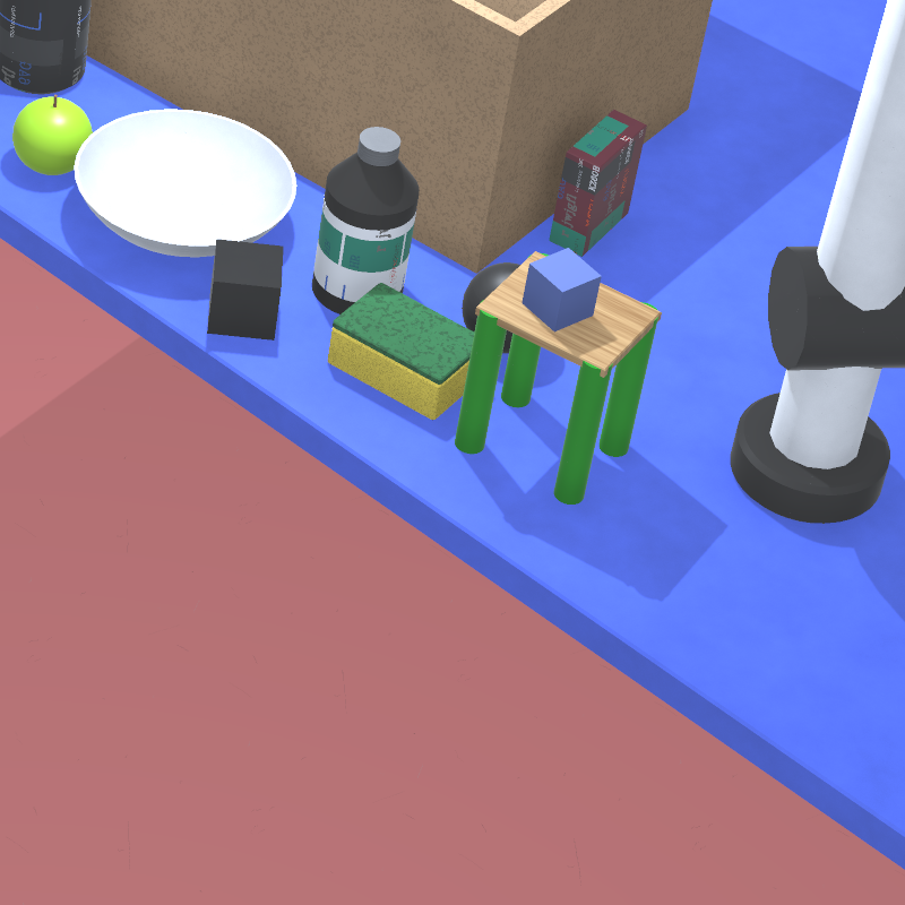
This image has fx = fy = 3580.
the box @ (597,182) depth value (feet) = 8.8
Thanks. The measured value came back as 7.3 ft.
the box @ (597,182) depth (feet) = 7.3
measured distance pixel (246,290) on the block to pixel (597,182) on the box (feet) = 0.8
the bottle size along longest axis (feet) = 0.4
